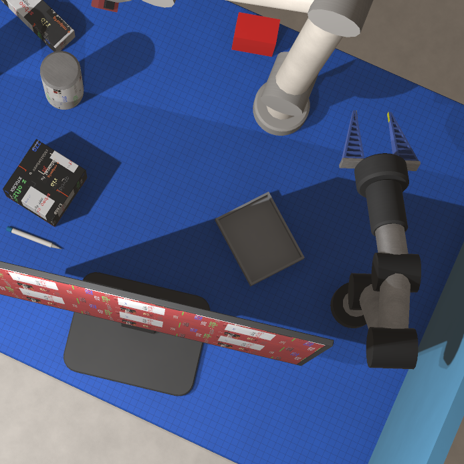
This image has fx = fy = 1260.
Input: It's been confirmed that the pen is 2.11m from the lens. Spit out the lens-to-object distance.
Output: 2.11m.
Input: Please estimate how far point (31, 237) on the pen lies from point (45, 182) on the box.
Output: Around 0.1m.
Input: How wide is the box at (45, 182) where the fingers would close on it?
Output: Around 0.11m.
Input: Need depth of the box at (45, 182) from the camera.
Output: Around 2.07m.
